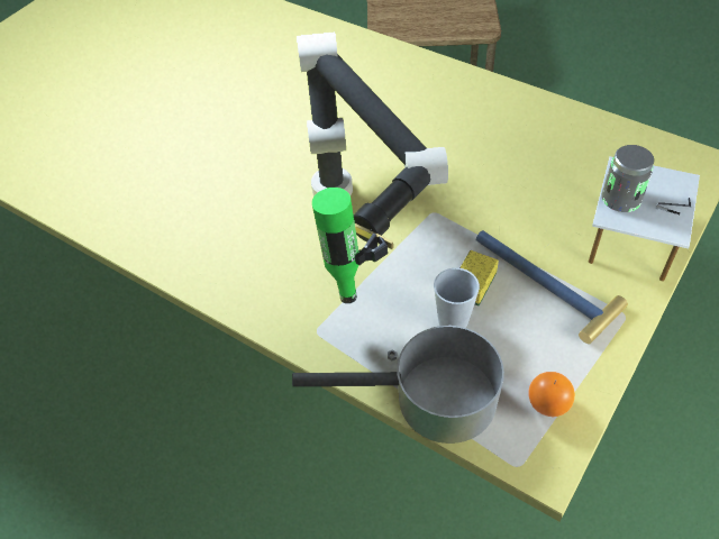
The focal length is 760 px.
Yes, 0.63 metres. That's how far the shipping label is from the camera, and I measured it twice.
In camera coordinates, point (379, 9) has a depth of 2.59 metres.
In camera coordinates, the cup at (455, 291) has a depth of 1.36 metres.
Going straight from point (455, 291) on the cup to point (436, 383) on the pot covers 0.17 metres.
